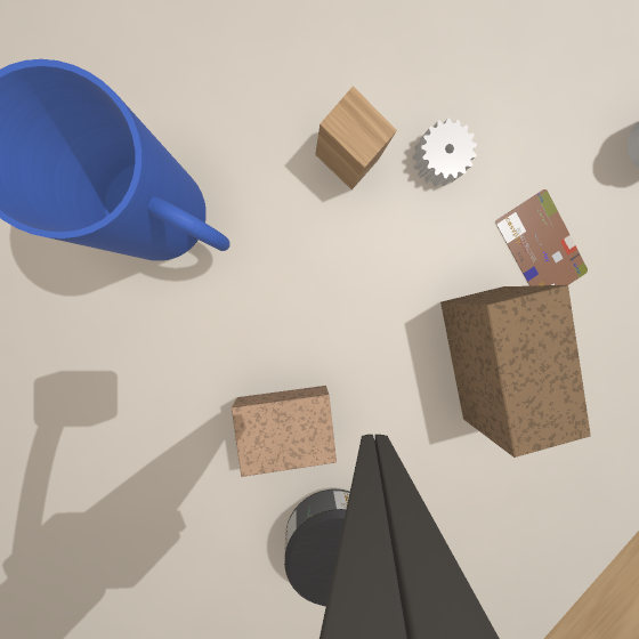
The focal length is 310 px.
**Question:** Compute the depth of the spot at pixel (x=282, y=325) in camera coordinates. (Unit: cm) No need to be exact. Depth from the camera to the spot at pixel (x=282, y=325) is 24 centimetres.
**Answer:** 24 centimetres

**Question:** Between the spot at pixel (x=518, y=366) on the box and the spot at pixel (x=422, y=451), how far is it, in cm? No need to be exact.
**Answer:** 11 centimetres

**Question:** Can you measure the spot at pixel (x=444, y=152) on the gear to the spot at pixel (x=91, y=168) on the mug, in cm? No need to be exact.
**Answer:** 23 centimetres

